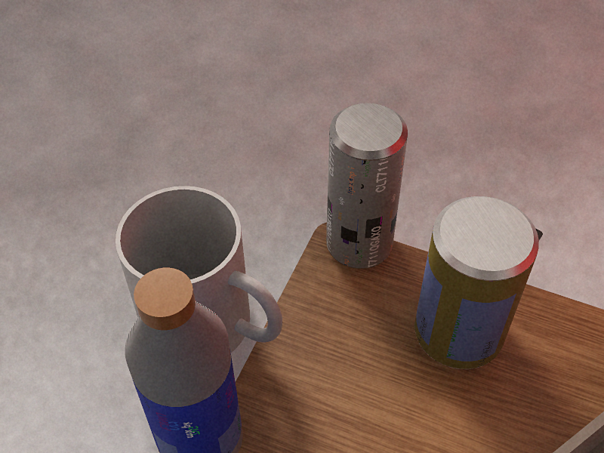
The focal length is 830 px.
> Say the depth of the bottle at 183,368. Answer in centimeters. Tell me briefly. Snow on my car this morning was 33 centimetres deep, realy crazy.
The bottle at 183,368 sits about 44.1 centimetres away.
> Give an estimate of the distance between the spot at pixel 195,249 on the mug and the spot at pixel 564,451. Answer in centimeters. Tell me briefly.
29 centimetres
